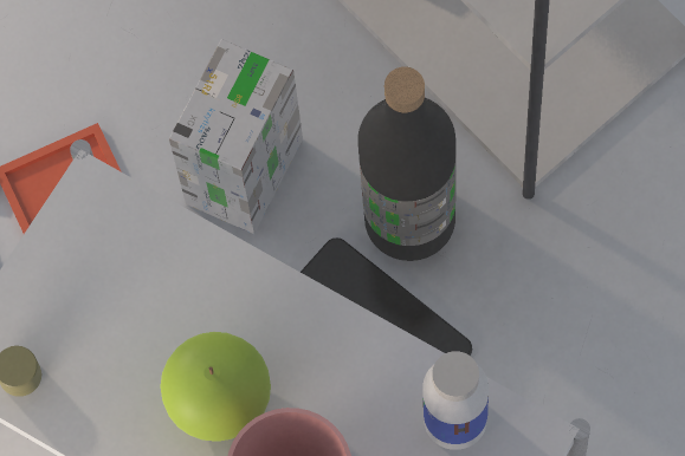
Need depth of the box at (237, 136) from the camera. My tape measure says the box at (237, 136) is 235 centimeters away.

235 centimeters.

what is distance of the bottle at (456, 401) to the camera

Around 192 centimeters.

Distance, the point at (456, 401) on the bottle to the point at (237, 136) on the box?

Around 49 centimeters.

